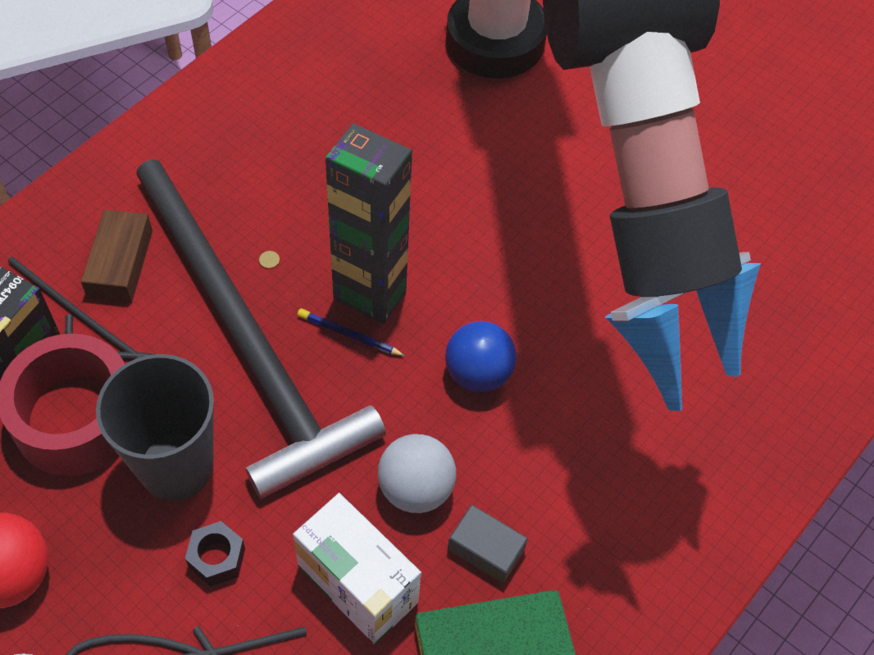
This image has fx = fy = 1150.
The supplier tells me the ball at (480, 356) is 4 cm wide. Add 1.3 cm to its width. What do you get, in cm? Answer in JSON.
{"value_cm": 5.3}
